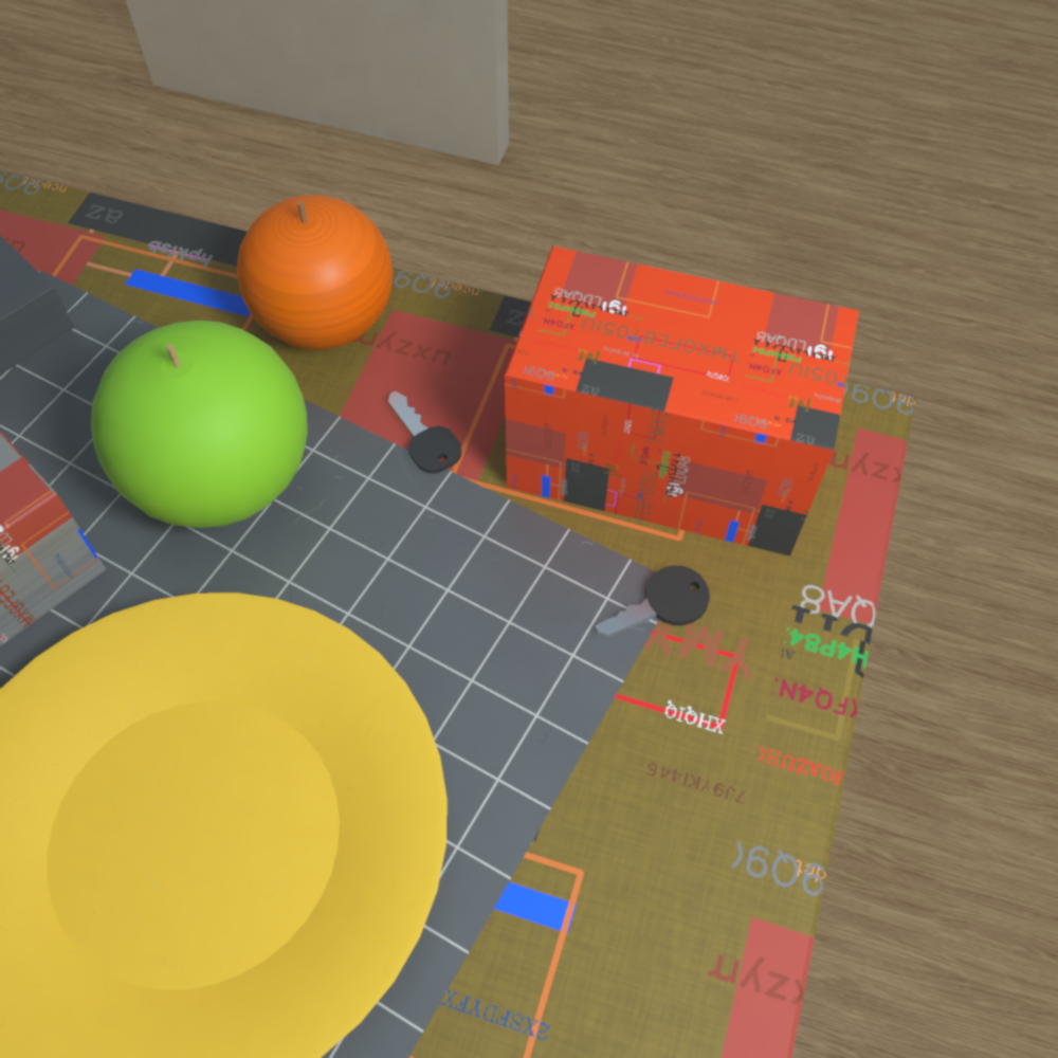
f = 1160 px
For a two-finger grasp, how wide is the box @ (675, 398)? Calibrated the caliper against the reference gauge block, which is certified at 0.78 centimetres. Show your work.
Distance from the camera: about 41.4 cm
Opposite edges: (508, 365), (836, 435)
Span in the image = sqrt((836 - 508)^2 + (435 - 365)^2) = 335 px
Real span = distance from the camera * span in the image / focal length = 41.4 * 335 / 1160 = 12.0 cm
